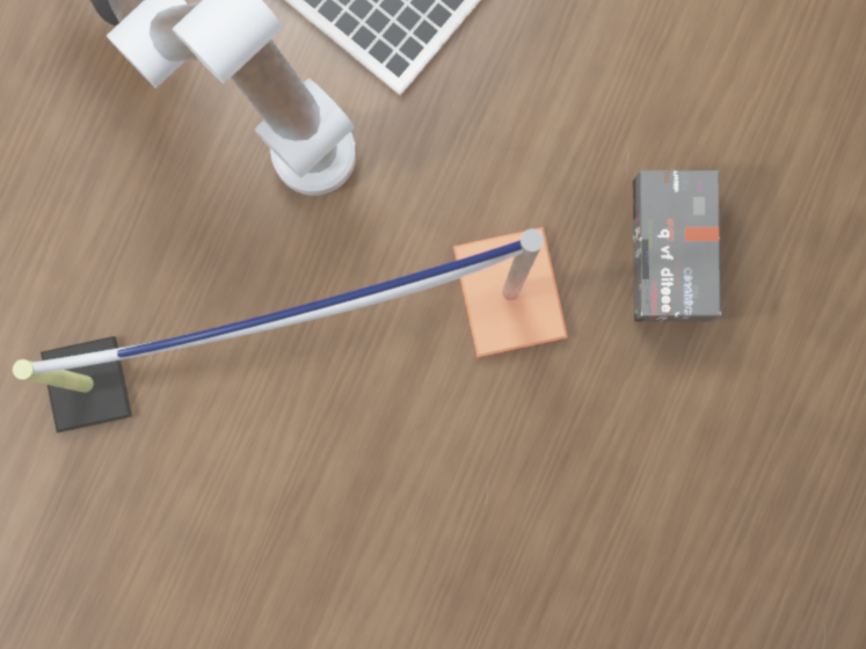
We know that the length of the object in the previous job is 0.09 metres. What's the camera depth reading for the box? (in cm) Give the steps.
True size ≈ 12.6 cm
Edges: (676, 170), (676, 320)
Size in pixels = 320 - 170 = 150 px
Focal length ≈ 2190 px
Depth = focal length × true size / size in pixels = 2190 × 12.6 / 150 = 184.0 cm
